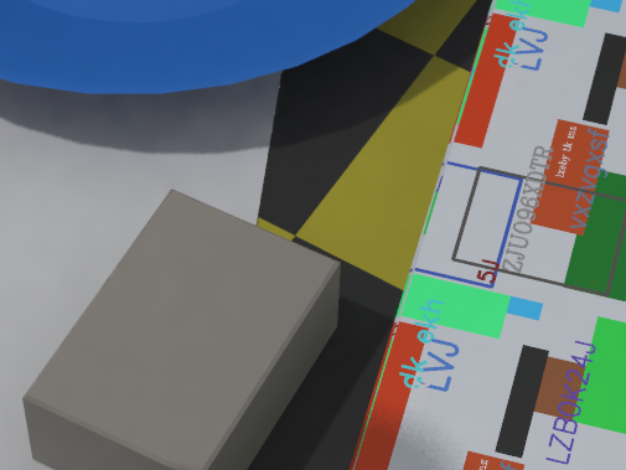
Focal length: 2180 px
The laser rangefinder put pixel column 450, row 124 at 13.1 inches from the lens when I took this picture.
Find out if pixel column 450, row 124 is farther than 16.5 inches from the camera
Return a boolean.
False
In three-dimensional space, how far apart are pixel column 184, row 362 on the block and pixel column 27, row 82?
2.1 inches
